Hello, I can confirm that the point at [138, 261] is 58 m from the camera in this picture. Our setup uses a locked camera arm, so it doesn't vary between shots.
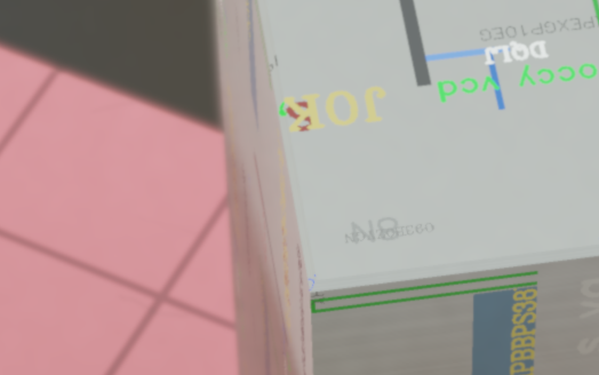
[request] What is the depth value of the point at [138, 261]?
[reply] It looks closer to 58 centimetres, so I'd double-check that 58 m.
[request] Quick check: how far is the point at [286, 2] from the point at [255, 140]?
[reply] 3.9 centimetres.
